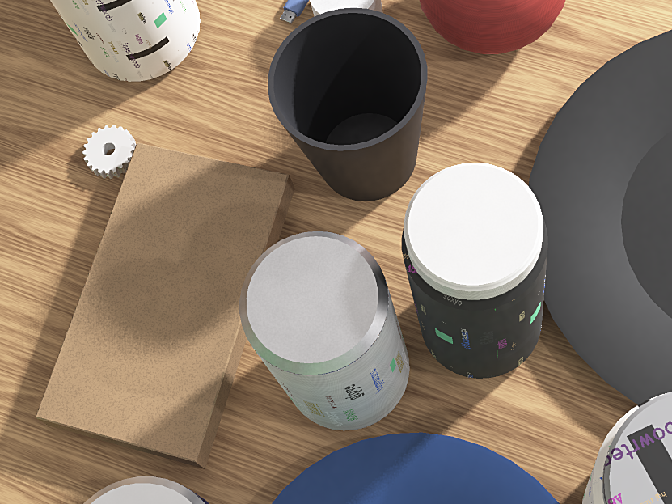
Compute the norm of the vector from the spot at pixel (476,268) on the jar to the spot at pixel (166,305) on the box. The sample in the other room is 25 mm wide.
about 208 mm

